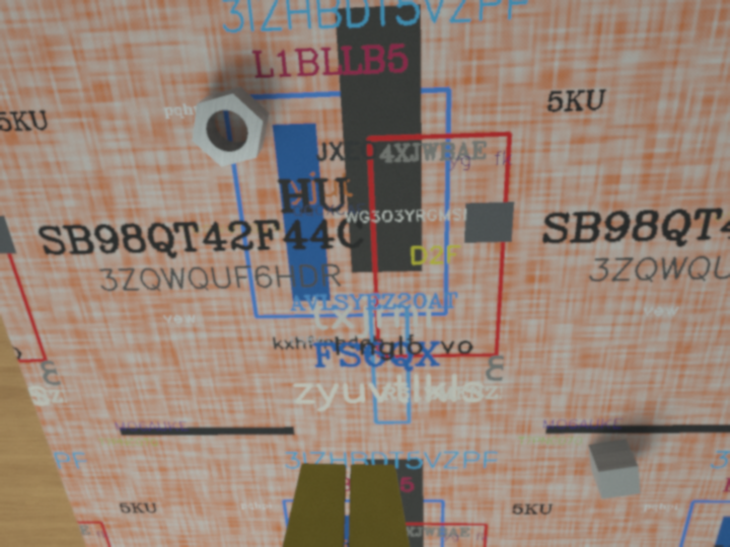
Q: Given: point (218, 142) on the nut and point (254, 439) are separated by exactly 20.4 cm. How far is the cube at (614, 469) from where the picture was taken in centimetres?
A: 38.5 cm
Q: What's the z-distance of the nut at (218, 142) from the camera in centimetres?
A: 31.5 cm
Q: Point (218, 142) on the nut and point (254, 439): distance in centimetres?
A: 20.4 cm
